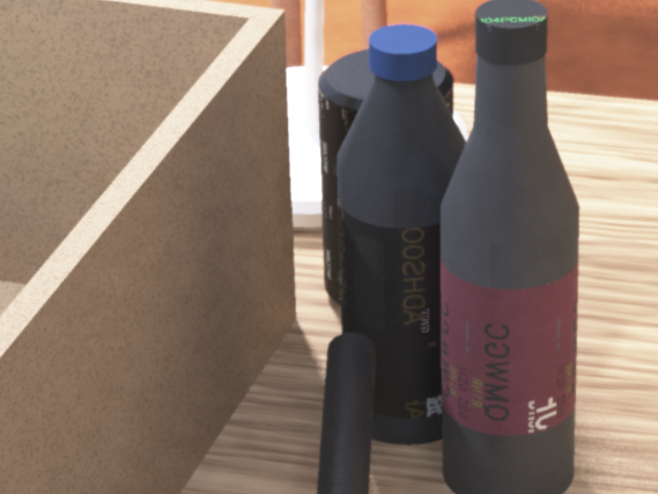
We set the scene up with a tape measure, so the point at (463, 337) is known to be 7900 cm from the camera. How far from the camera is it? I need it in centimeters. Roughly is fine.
It looks closer to 122 cm, so I'd double-check that 7900 cm.
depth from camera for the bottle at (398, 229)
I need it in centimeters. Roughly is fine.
Approximately 125 cm.
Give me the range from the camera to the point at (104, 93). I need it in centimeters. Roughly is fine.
Approximately 136 cm.
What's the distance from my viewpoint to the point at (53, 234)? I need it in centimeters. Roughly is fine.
Approximately 141 cm.
